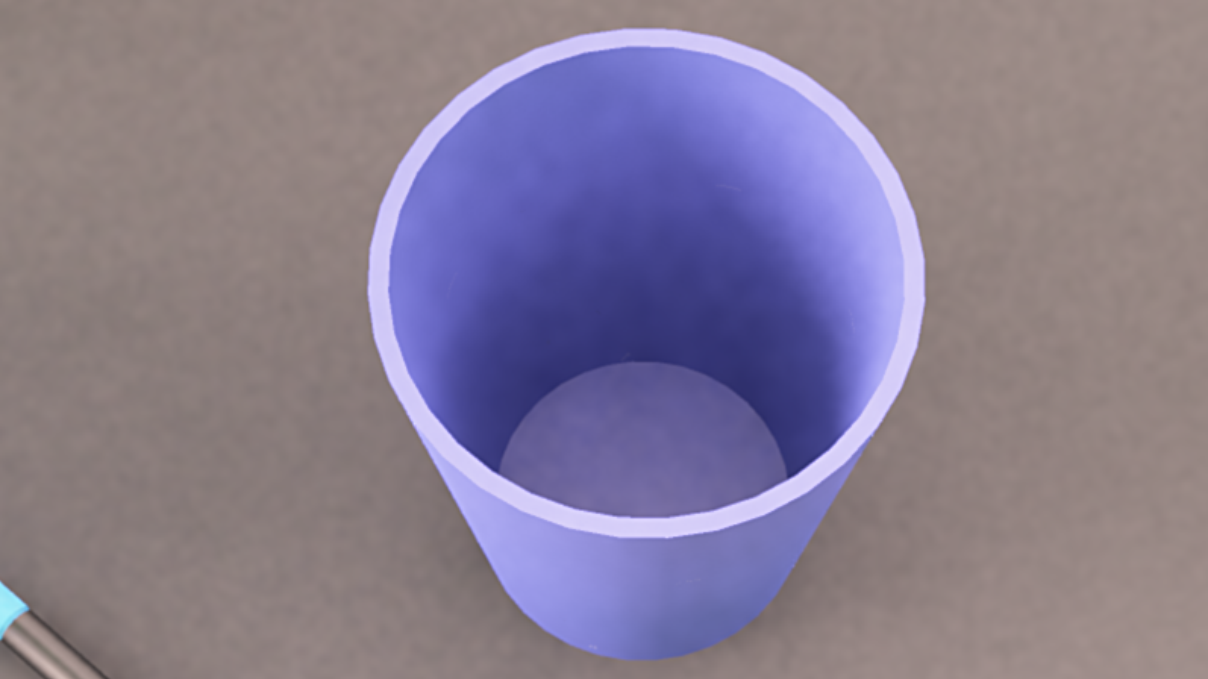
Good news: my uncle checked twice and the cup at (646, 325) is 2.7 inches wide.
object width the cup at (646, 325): 2.7 inches
